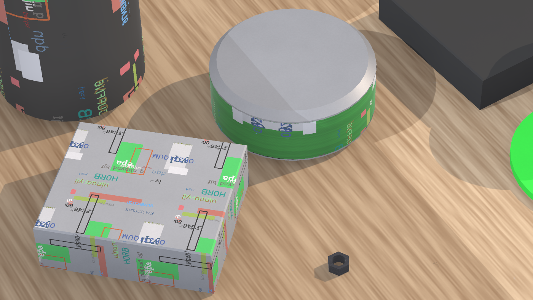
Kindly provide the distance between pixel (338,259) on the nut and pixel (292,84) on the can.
Roughly 9.5 cm
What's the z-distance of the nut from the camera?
Roughly 74.2 cm
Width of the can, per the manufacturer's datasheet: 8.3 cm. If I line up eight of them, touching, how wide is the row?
66.4 cm
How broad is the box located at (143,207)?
Roughly 9 cm
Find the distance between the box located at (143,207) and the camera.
Roughly 73.4 cm
